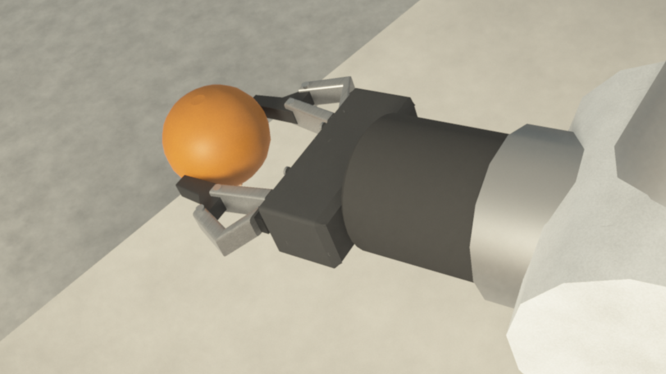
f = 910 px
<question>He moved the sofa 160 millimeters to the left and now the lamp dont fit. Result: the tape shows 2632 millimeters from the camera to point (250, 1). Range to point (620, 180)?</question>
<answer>337 millimeters</answer>
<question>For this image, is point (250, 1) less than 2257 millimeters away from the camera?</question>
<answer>no</answer>
